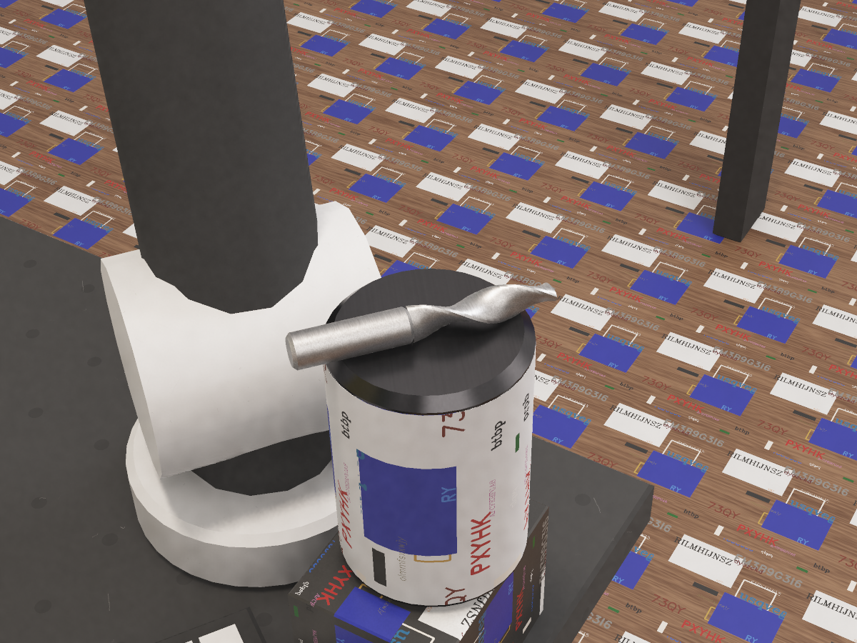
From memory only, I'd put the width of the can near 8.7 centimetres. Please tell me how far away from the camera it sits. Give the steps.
Physical span ≈ 7.2 cm
Endpoints: (333, 472), (530, 454)
Span in the image = √((530 - 333)² + (472 - 454)²) = 198 px
Focal length ≈ 1390 px
Depth = focal length × physical span / span in the image = 1390 × 7.2 / 198 = 50.5 cm
